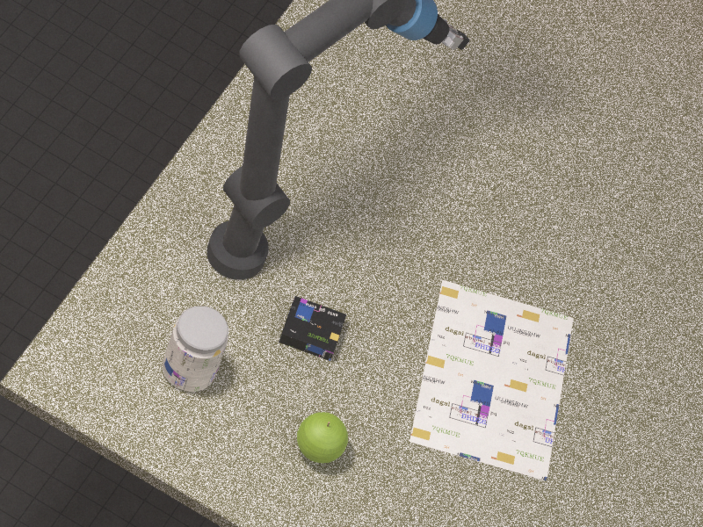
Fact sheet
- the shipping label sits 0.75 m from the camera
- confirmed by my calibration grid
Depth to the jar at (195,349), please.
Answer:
3.72 m
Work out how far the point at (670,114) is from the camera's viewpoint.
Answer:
4.31 m
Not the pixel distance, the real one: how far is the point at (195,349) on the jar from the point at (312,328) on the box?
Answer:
0.24 m
